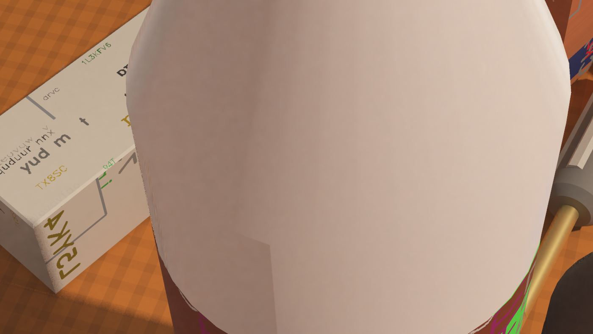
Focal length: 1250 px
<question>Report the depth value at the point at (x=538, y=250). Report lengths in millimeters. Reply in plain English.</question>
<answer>Roughly 397 mm.</answer>
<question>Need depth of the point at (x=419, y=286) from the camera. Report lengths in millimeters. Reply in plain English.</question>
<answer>203 mm.</answer>
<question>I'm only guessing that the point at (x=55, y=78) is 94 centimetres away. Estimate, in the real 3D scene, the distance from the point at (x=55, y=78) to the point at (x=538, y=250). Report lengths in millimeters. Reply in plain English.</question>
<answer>~166 mm</answer>
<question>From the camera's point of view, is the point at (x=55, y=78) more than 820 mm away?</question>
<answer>No.</answer>
